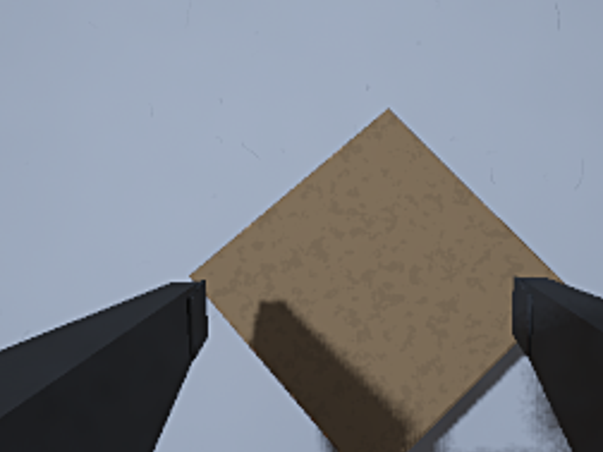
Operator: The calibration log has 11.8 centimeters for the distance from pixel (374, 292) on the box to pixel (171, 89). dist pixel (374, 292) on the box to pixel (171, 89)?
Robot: 11.8 centimeters.
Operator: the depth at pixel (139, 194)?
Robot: 24.9 centimeters.
